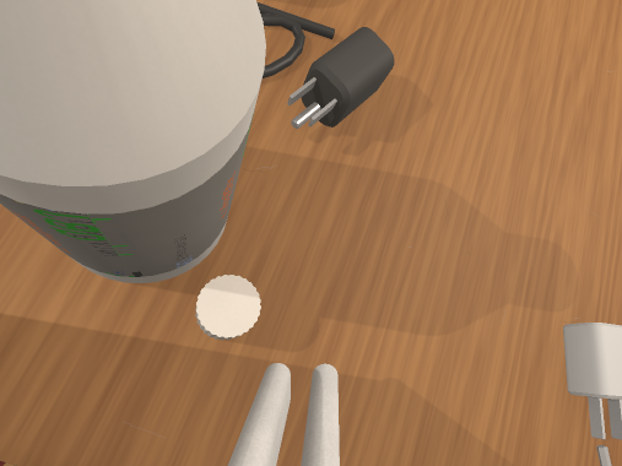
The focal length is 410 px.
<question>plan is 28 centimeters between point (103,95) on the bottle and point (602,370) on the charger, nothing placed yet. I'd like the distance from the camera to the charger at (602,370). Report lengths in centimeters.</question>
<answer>18.3 centimeters</answer>
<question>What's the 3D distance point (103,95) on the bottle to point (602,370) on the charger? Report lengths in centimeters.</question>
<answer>22.1 centimeters</answer>
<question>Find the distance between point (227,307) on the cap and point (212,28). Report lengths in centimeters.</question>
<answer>9.7 centimeters</answer>
